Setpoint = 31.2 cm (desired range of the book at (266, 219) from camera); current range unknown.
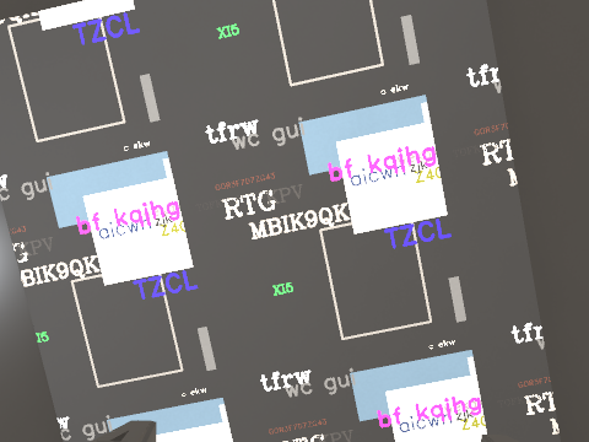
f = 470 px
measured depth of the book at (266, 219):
13.2 cm
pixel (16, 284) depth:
14.3 cm
